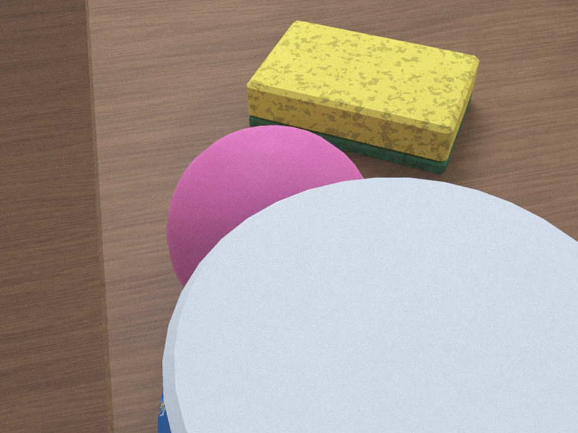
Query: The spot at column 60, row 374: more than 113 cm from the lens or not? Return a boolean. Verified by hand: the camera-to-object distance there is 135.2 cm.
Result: true
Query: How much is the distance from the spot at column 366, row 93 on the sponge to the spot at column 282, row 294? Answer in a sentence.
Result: It comes to 25.4 cm.
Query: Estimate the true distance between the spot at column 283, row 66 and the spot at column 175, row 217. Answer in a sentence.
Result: I get 16.2 cm.
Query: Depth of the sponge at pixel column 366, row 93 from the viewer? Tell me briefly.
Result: Depth: 38.4 cm.
